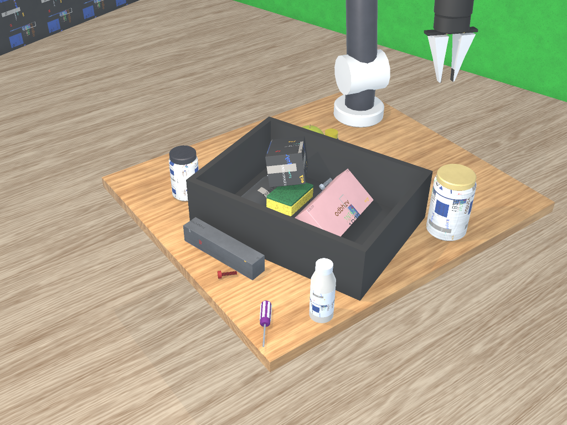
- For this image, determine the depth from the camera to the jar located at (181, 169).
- 147cm
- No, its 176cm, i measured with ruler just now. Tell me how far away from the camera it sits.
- 176cm
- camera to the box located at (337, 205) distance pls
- 169cm
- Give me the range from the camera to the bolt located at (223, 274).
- 160cm
